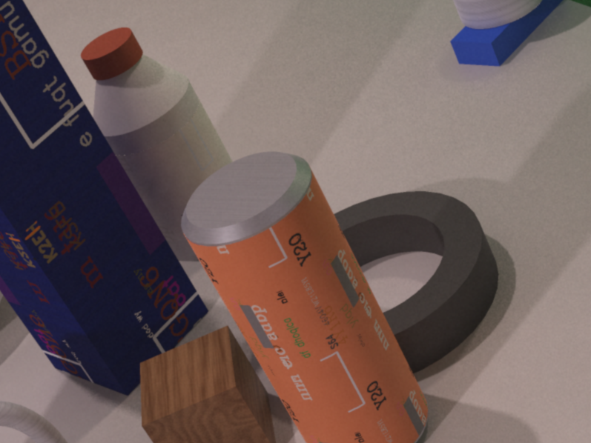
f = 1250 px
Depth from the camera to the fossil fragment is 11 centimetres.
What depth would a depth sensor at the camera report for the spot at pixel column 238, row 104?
Approx. 83 centimetres
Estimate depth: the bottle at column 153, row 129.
Approx. 65 centimetres
